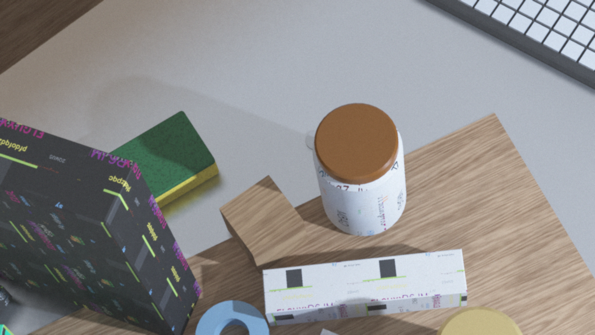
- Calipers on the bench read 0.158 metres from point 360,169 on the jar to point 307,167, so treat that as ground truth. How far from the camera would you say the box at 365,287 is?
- 1.199 metres
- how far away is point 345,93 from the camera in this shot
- 1.322 metres
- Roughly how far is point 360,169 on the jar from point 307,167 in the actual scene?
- 0.158 metres
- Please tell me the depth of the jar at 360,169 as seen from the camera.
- 1.143 metres
